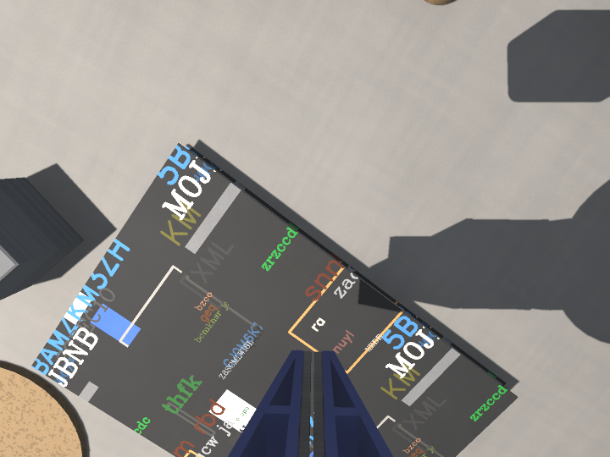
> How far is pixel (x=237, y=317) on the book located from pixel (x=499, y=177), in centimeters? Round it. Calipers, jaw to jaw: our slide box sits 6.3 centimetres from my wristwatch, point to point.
14 centimetres
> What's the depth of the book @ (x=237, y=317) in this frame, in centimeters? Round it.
16 centimetres
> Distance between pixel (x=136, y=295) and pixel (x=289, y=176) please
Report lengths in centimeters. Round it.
9 centimetres
